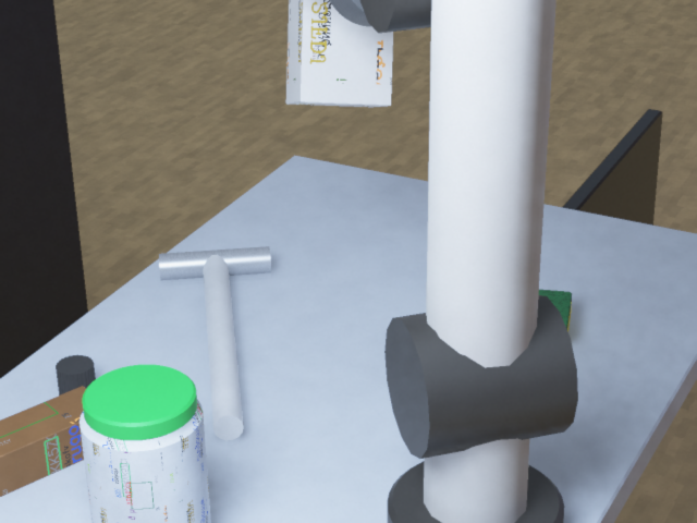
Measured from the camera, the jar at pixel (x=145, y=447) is 106 centimetres away.
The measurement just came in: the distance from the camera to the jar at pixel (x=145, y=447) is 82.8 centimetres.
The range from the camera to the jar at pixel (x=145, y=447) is 82.8 centimetres.
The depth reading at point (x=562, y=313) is 109.2 centimetres.
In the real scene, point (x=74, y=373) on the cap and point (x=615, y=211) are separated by 130.2 centimetres, point to point.
